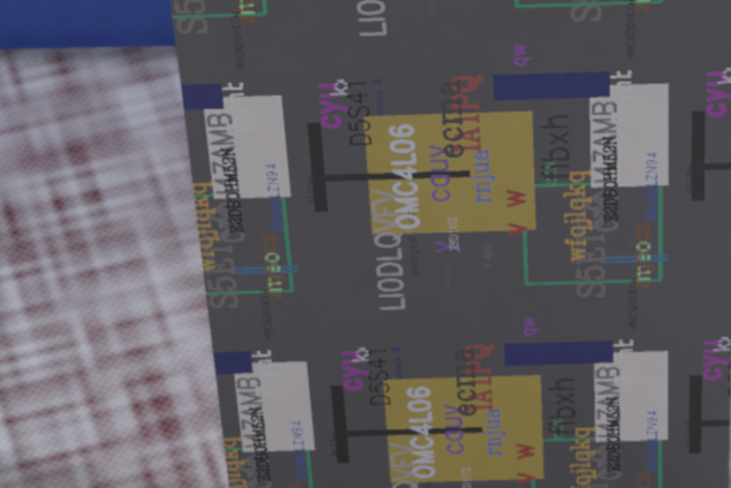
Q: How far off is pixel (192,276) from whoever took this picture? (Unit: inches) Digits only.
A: 30.5
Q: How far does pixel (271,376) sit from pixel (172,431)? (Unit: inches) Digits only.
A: 3.4
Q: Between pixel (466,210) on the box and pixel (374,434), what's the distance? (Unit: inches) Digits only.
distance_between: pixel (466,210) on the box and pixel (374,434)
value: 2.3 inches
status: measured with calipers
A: 2.3
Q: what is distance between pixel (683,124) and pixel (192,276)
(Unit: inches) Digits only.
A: 7.2
